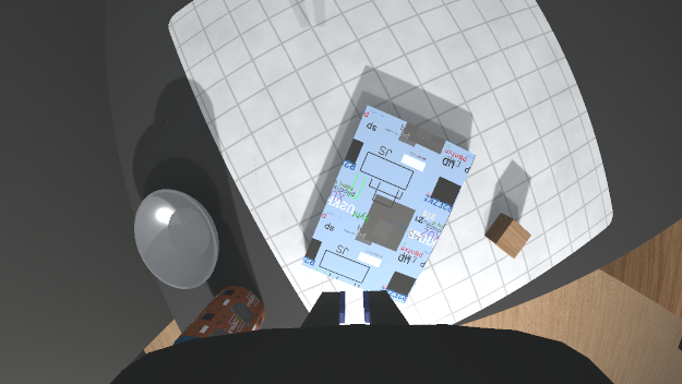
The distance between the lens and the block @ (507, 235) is 28.3 centimeters.
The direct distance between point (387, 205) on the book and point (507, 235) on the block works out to 13.5 centimeters.
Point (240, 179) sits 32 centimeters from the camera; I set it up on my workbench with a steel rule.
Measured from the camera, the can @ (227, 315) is 27.3 centimeters away.
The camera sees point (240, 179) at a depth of 32 centimeters.
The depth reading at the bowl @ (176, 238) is 33.3 centimeters.
